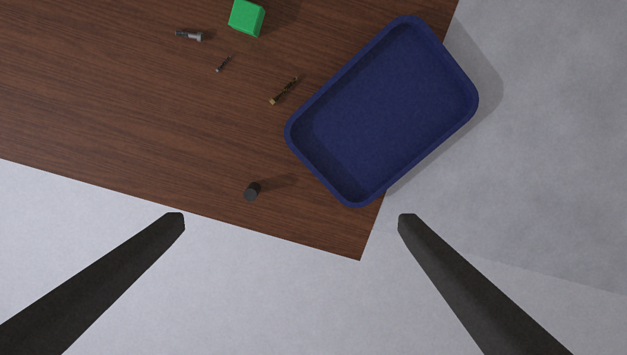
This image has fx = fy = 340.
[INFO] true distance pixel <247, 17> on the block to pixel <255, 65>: 5.7 centimetres
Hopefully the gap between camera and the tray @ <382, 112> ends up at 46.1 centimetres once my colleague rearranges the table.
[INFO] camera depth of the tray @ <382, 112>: 42.5 centimetres
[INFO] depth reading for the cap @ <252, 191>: 42.2 centimetres
